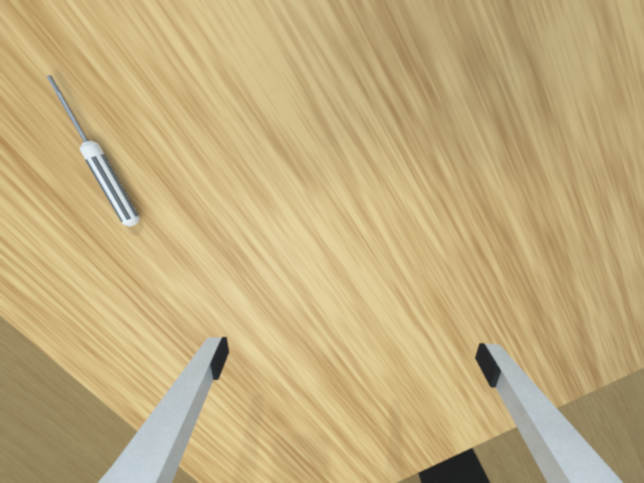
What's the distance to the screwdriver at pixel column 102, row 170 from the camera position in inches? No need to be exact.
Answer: The camera is 8 inches from the screwdriver at pixel column 102, row 170.
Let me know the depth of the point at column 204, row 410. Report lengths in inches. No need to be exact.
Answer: 12 inches from the camera.
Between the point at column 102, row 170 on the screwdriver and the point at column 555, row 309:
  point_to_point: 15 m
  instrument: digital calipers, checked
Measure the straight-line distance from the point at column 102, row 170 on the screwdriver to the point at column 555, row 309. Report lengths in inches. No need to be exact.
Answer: Roughly 15 inches. The 15 m figure must have the wrong number or unit.
